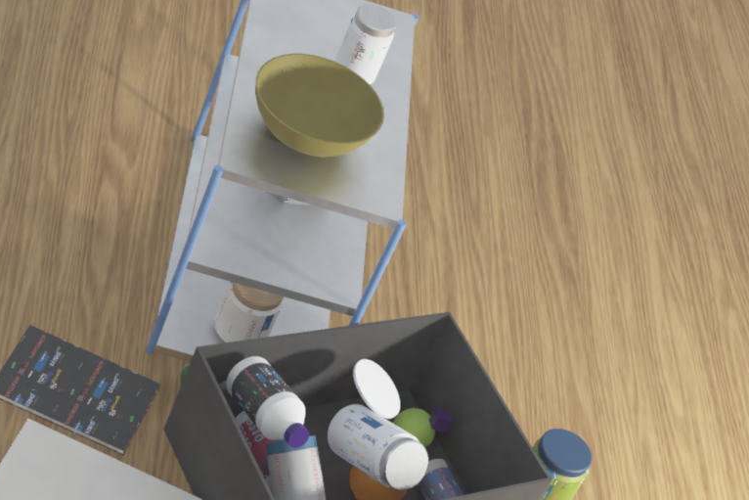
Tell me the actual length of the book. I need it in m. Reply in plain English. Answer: Maybe 0.2 m.
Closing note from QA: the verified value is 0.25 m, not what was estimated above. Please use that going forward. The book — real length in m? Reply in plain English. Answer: It's 0.25 m long.
